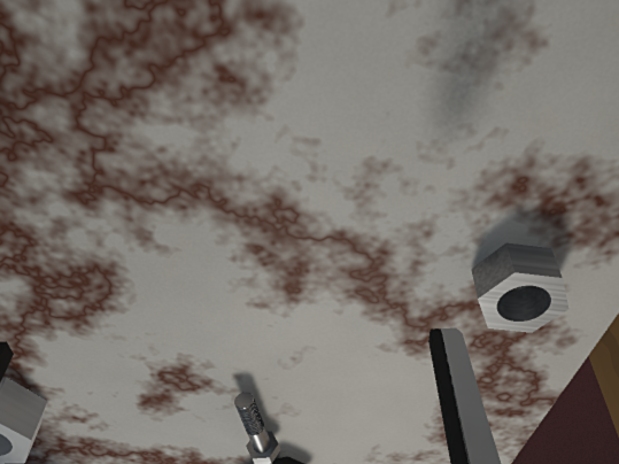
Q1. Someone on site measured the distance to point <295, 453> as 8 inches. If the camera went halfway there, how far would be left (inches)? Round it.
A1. Going by the figure you gave, it's 4 inches.

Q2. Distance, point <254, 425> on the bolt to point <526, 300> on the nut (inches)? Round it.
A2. Straight line: 3 inches.

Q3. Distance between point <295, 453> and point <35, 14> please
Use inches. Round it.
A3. 6 inches

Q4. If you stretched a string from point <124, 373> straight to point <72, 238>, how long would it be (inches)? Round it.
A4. Straight line: 2 inches.

